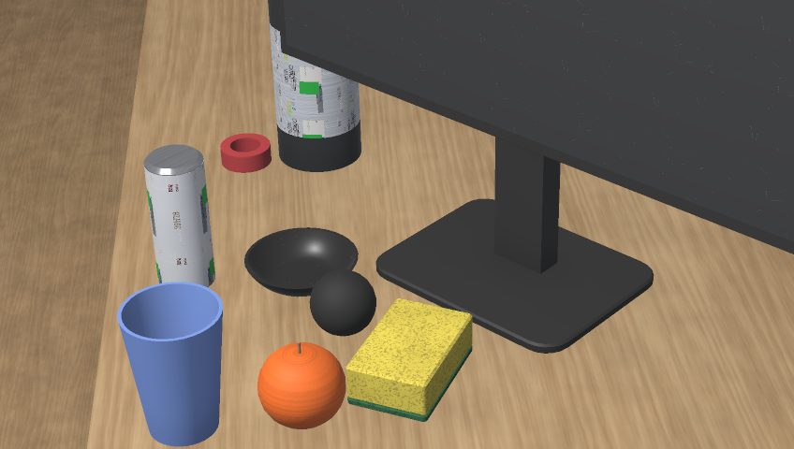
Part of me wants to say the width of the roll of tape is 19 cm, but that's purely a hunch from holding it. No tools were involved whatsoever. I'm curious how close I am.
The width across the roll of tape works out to 5 cm.
